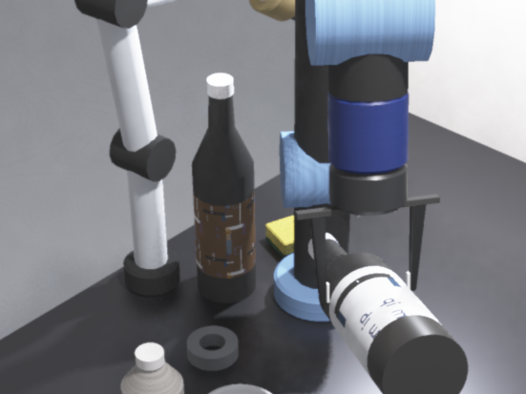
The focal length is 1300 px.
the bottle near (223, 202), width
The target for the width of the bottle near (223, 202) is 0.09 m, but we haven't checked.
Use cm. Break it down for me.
Distance: about 158.0 cm
Endpoints: (193, 189), (254, 187)
Size in pixels = sqrt((254 - 193)^2 + (189 - 187)^2) = 61 px
Physical size = distance * size in pixels / focal length = 158.0 * 61 / 1300 = 7.4 cm
